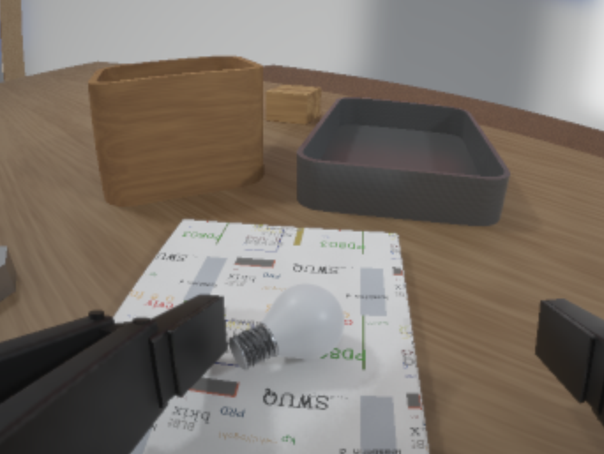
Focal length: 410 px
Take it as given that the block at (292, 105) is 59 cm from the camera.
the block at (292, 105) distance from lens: 59 cm
